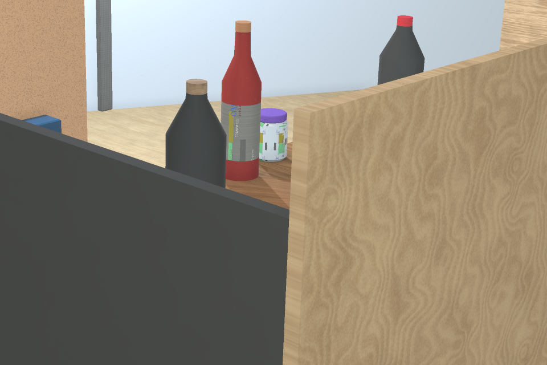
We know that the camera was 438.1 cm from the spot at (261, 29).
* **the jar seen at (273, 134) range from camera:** 188.5 cm
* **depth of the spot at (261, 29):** 438.1 cm
